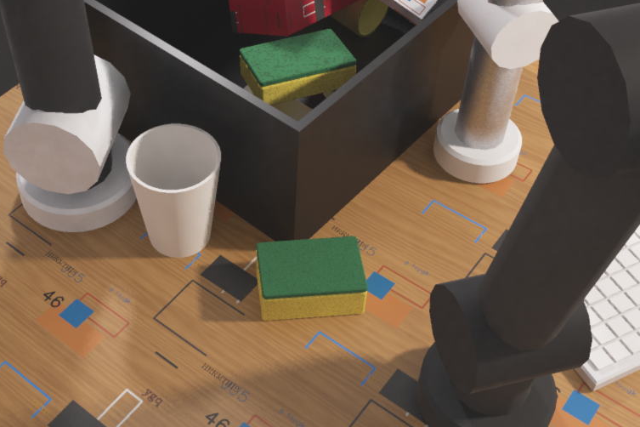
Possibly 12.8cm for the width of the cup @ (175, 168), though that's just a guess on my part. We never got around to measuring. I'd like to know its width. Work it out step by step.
Distance from the camera: about 87.9 cm
Opposite edges: (132, 184), (215, 195)
Size in pixels = sqrt((215 - 132)^2 + (195 - 184)^2) = 84 px
Focal length: about 950 px
Actual size = distance from the camera * size in pixels / focal length = 87.9 * 84 / 950 = 7.8 cm
